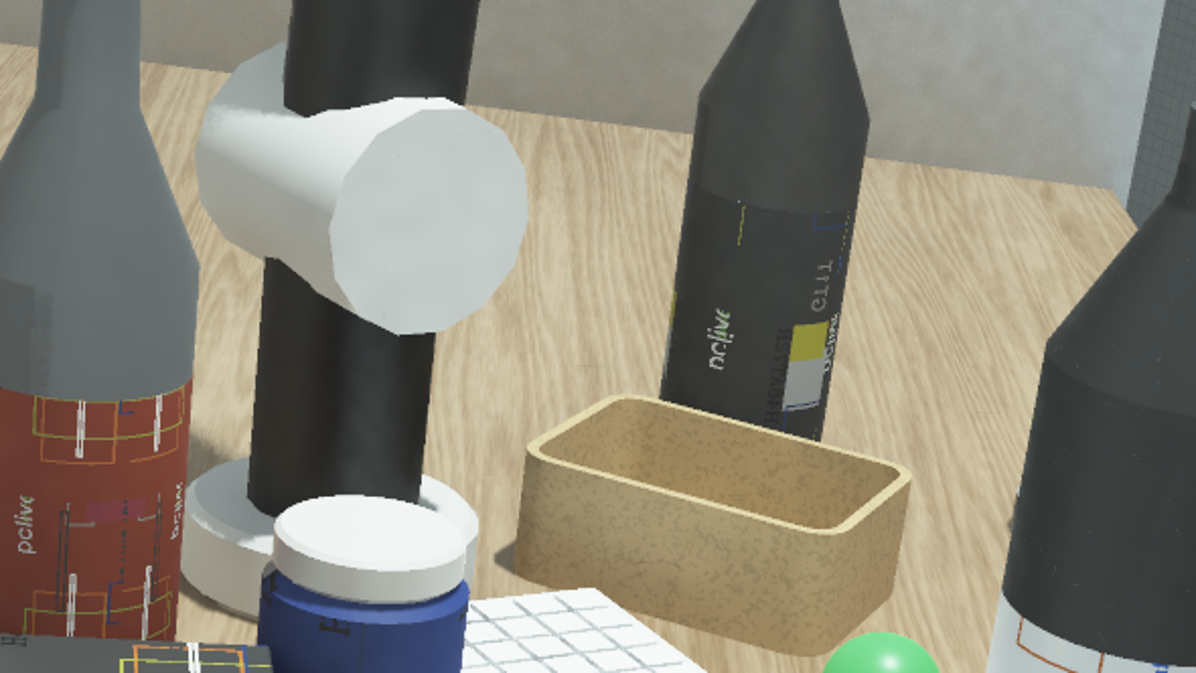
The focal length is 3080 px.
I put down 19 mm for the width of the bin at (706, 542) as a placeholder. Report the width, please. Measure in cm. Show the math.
Depth ≈ 130.6 cm
Endpoints: (524, 474), (894, 573)
Size in pixels = √((894 − 524)² + (573 − 474)²) = 383 px
Real size = depth × size in pixels / focal length = 130.6 × 383 / 3080 = 16.2 cm
